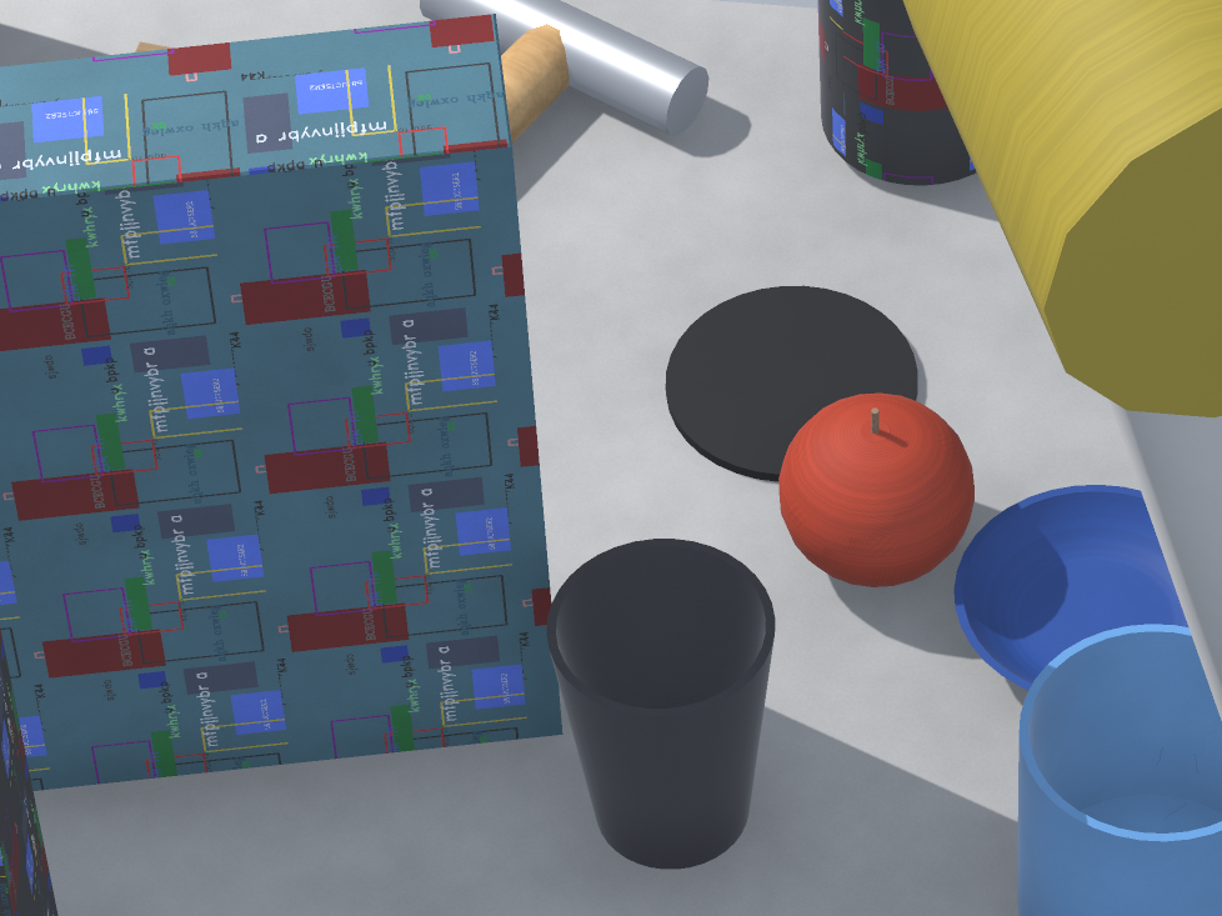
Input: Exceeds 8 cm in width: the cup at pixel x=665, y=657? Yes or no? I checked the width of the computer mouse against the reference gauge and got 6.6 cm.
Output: No.
